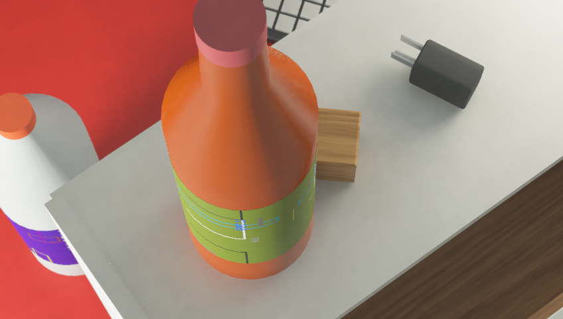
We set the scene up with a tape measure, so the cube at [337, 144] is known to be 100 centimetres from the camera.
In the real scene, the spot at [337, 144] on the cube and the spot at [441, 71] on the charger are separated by 9.6 centimetres, point to point.
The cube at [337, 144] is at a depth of 100 centimetres.
